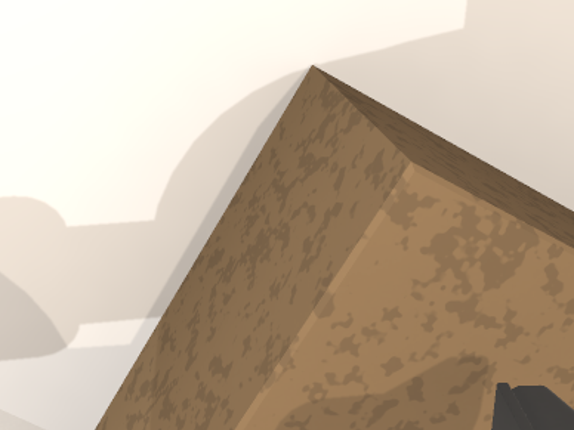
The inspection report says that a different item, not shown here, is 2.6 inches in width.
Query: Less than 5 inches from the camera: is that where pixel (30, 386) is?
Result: No.
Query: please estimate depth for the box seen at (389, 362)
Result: Roughly 4.6 inches.
